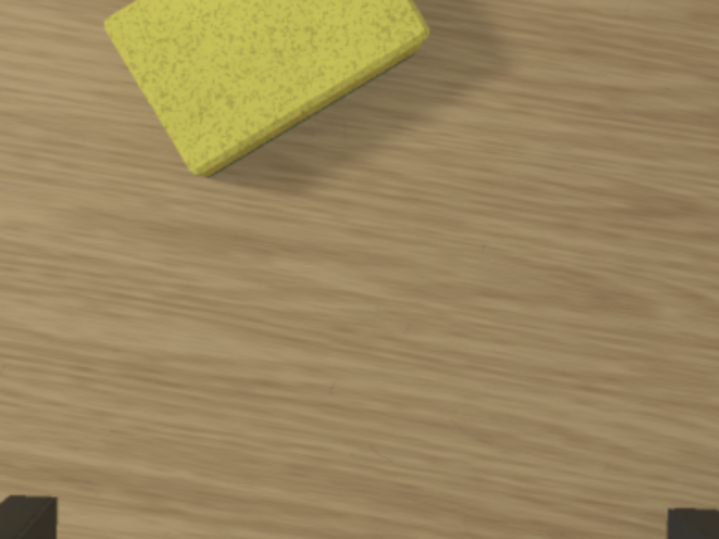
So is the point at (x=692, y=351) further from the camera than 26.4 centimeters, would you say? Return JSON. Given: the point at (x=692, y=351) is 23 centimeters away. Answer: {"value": false}
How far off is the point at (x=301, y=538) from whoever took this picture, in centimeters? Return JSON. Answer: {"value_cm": 22.5}
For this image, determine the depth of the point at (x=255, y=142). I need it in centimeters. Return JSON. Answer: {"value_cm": 19.4}
